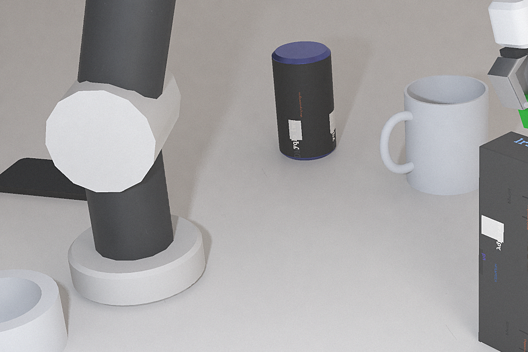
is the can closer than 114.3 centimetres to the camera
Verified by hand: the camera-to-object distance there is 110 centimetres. Yep
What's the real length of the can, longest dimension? 11.8 centimetres.
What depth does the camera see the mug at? 101.8 centimetres.
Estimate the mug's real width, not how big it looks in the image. 10 centimetres wide.
